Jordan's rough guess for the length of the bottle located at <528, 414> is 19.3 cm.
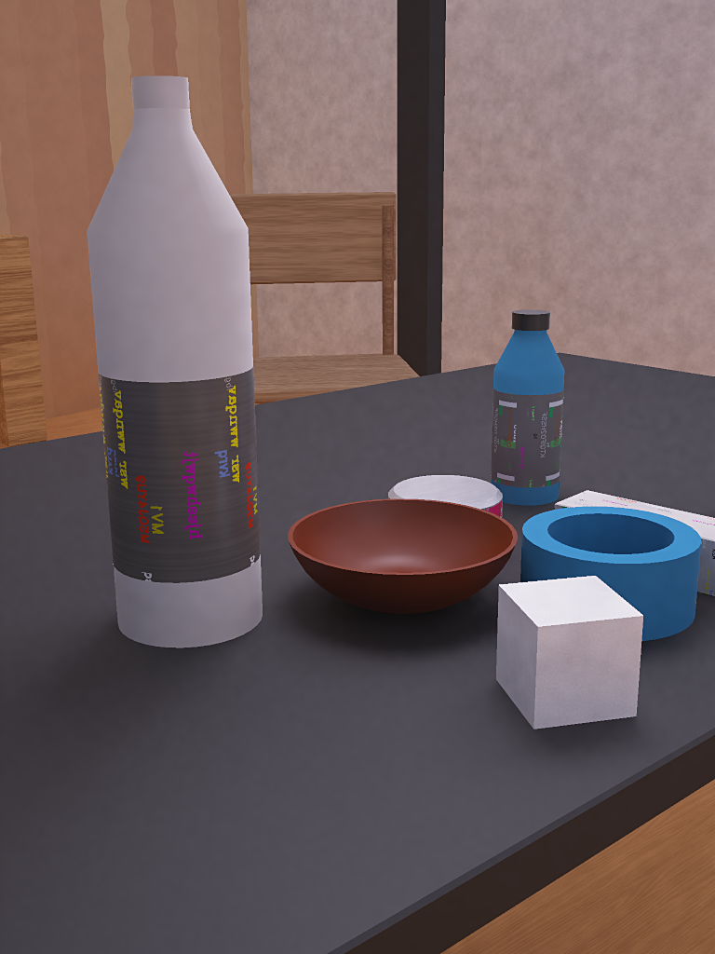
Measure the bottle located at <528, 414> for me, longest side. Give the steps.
Distance ~ 84.2 cm
Edges: (525, 504), (530, 310)
Apparent size = sqrt((530 - 525)**2 + (504 - 310)**2) = 194 px
Focal length ~ 1050 px
True size = distance * apparent size / focal length = 84.2 * 194 / 1050 = 15.6 cm
